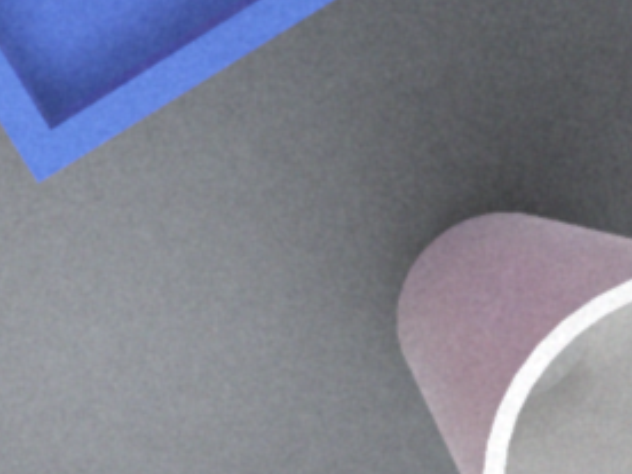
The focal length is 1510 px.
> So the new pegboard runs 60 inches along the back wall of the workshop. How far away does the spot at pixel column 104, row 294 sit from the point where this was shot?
The spot at pixel column 104, row 294 sits 13.1 inches from the camera.
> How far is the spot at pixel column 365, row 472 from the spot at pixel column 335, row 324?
The distance from the spot at pixel column 365, row 472 to the spot at pixel column 335, row 324 is 1.4 inches.
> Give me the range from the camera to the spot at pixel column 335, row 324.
The distance from the camera to the spot at pixel column 335, row 324 is 13.5 inches.
